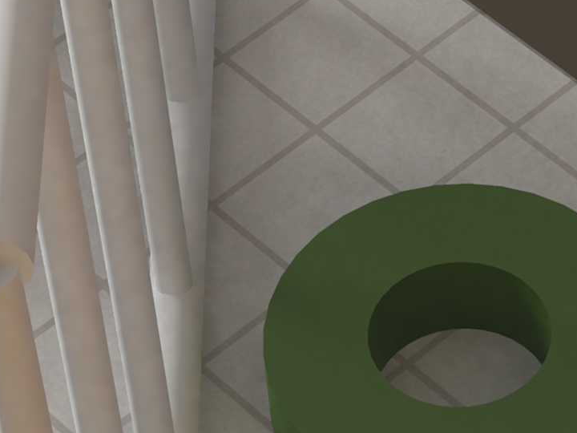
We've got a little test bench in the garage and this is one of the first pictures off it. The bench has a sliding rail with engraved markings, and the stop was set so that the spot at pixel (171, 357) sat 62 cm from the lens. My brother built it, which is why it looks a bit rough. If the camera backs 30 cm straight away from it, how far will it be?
92 cm

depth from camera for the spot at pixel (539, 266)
61.8 cm

